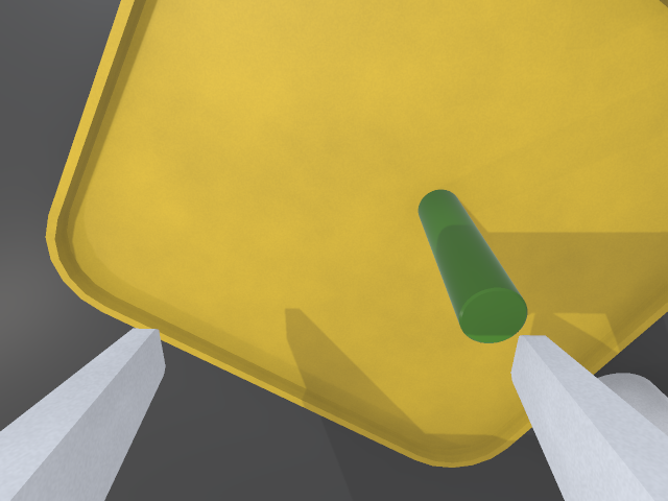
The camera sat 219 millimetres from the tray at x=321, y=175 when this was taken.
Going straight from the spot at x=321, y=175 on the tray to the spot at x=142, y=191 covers 93 millimetres.
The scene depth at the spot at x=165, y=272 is 247 millimetres.
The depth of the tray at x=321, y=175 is 219 millimetres.
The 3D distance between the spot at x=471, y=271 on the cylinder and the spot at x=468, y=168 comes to 86 millimetres.
